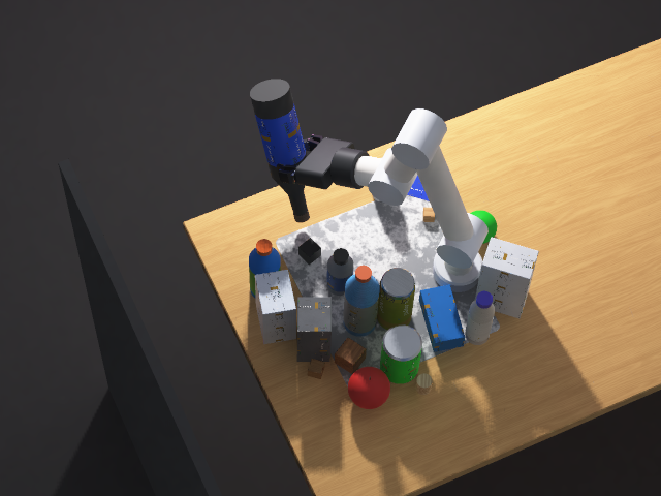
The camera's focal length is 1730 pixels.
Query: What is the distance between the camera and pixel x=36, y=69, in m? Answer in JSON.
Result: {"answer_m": 4.35}
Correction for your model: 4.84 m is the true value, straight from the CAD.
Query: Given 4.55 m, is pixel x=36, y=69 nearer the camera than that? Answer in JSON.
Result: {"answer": false}
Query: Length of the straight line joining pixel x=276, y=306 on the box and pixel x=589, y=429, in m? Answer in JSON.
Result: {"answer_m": 1.14}
